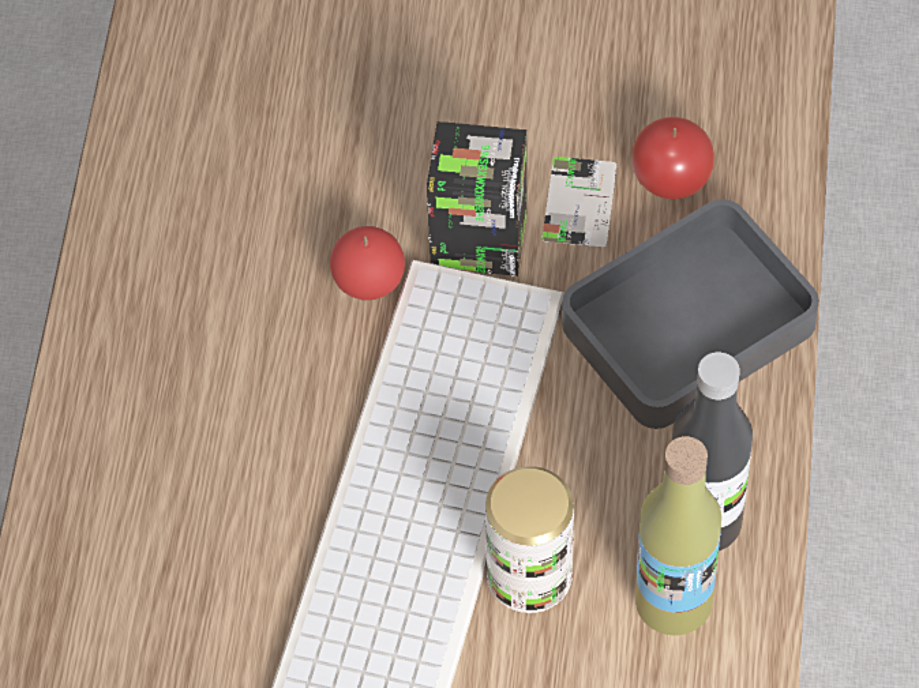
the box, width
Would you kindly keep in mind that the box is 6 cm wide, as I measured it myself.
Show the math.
Real span ≈ 6.0 cm (your figure)
Answer: 6.0 cm
